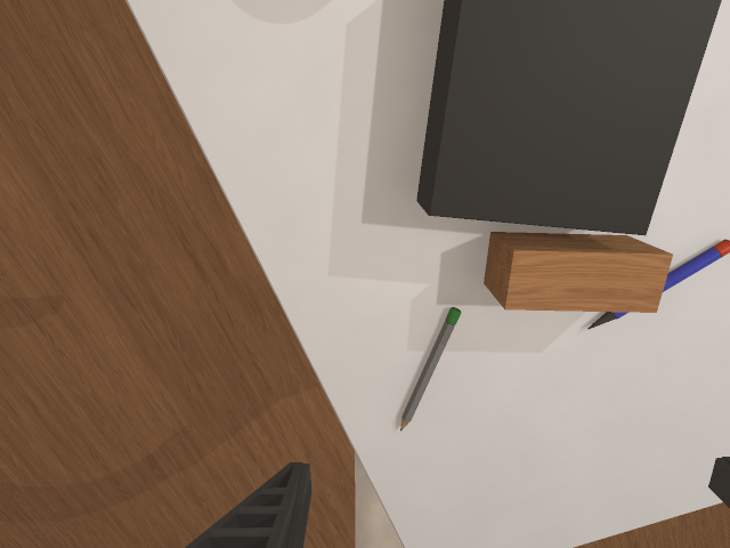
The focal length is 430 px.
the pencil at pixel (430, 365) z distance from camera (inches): 15
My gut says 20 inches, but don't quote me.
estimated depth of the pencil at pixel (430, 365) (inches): 15
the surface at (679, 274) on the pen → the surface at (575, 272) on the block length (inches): 5
